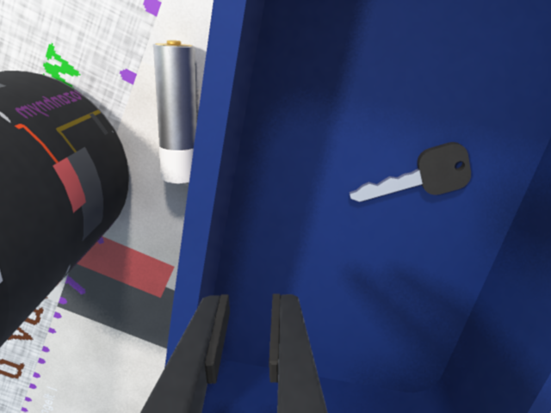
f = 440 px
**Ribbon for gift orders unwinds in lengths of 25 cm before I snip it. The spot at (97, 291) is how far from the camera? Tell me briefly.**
The depth is 20.8 cm.

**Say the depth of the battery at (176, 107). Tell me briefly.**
The depth is 15.8 cm.

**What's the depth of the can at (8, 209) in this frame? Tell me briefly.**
Its depth is about 10.9 cm.

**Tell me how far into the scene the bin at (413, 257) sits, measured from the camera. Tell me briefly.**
That's 18.9 cm.

